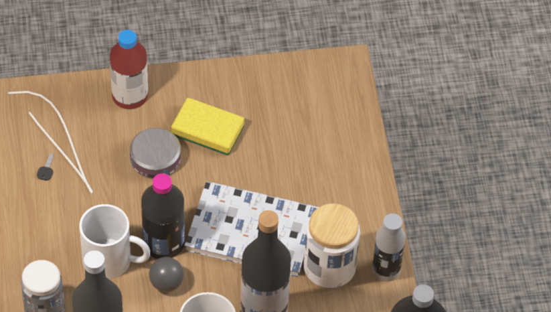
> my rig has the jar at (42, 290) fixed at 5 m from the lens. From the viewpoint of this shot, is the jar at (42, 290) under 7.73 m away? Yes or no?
Yes.
